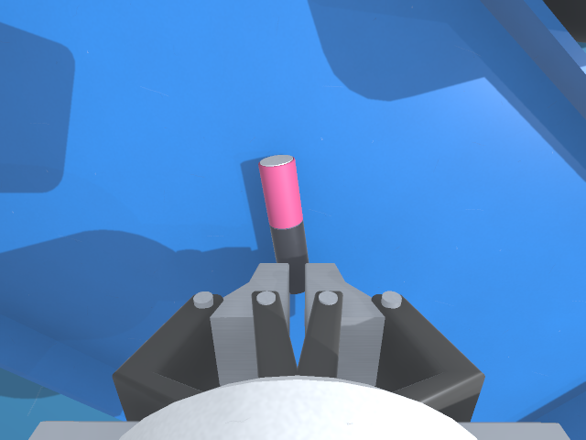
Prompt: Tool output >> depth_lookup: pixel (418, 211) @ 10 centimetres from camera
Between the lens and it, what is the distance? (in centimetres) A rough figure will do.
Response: 10 centimetres.

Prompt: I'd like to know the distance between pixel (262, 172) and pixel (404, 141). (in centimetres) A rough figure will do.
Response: 4 centimetres.

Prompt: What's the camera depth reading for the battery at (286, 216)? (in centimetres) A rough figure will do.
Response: 9 centimetres.

